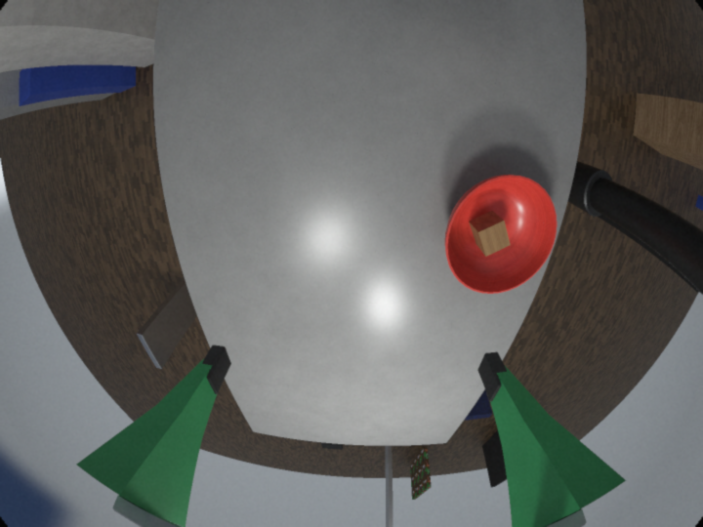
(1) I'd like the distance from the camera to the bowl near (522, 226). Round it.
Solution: 38 cm.
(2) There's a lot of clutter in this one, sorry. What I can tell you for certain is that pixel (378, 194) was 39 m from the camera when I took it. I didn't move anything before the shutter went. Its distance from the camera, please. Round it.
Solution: 39 m can't be right. It looks like about 39 cm.
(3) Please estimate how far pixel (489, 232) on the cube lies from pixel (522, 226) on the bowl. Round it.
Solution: 9 cm.
